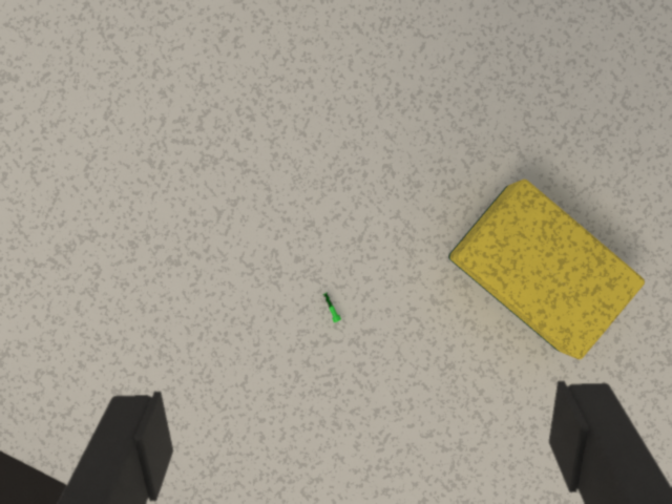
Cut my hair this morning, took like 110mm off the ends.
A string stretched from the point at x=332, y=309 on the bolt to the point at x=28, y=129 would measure 248mm.
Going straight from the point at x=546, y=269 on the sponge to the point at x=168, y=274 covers 257mm.
